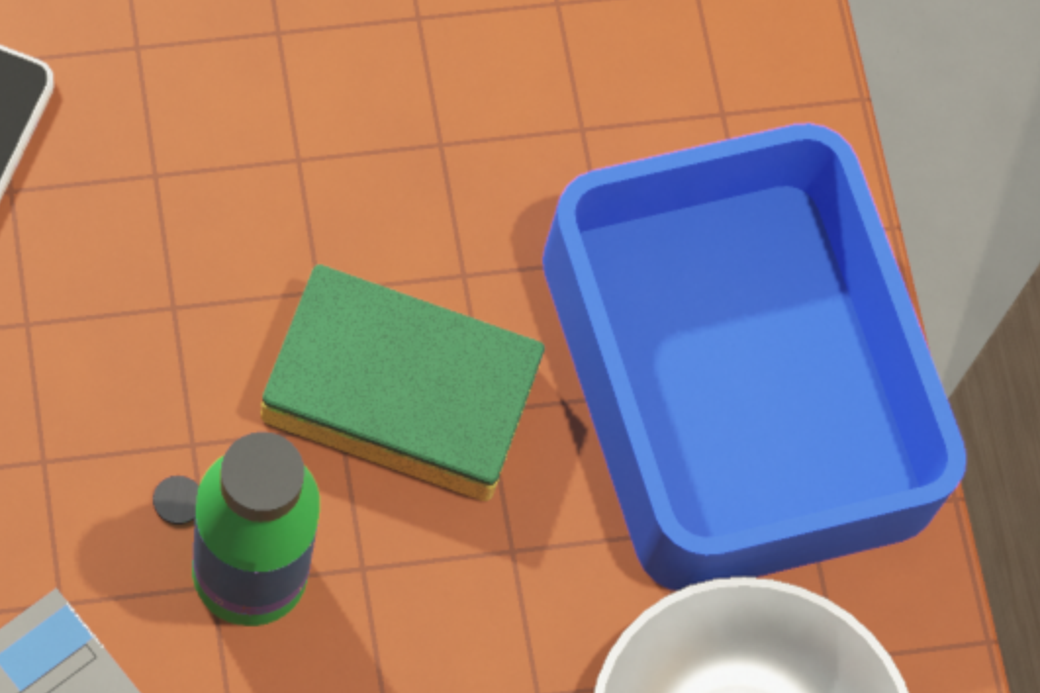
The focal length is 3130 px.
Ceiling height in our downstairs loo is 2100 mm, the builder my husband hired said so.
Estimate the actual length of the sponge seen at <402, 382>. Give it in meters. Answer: roughly 0.097 m
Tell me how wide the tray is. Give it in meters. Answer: roughly 0.132 m
